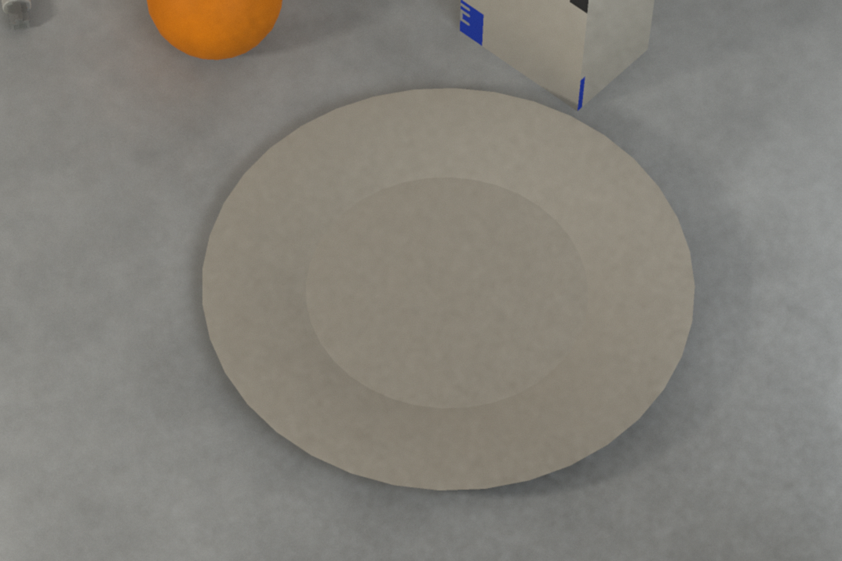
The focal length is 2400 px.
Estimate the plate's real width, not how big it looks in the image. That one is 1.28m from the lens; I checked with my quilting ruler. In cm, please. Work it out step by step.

Distance from the camera ≈ 128.0 cm, as given
Opposite edges: (202, 289), (694, 289)
Size in pixels = 694 - 202 = 492 px
Actual size = distance from the camera · size in pixels / focal length = 128.0 · 492 / 2400 = 26.2 cm
